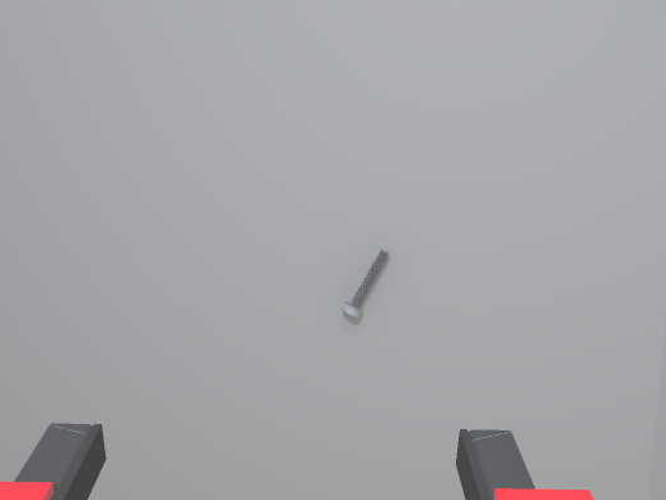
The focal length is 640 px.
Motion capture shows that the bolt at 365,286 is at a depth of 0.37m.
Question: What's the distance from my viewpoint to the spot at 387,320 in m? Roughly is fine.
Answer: 0.38m

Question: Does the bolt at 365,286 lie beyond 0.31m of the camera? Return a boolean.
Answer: true

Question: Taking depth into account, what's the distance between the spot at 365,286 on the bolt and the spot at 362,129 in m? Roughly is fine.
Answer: 0.09m

